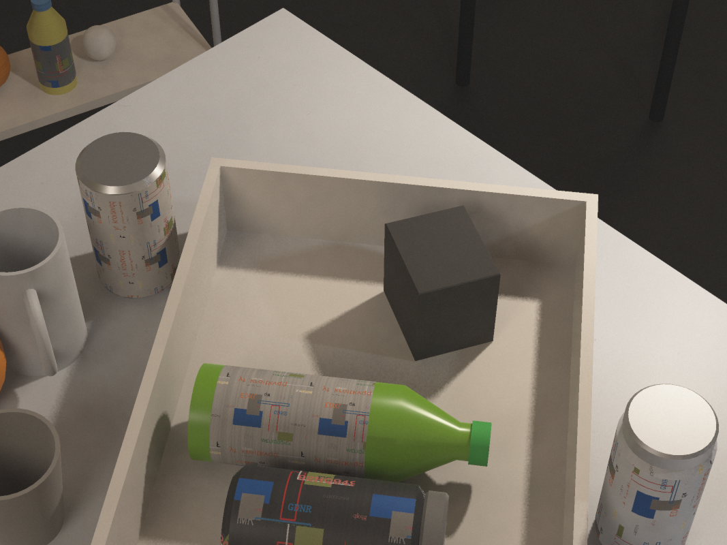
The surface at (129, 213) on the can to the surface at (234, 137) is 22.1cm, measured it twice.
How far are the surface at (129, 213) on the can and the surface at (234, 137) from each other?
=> 22.1cm
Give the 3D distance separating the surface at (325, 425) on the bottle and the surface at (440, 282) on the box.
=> 14cm
